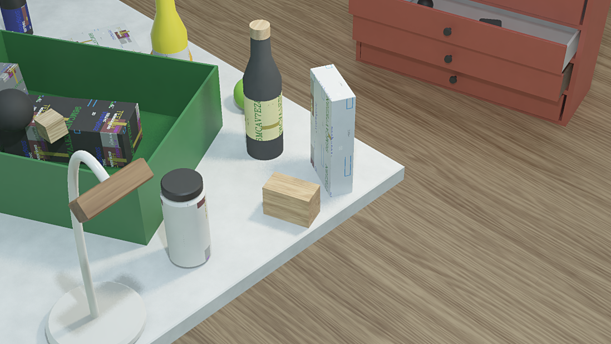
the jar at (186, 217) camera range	116 cm
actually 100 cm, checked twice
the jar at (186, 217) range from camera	100 cm
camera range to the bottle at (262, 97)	114.6 cm
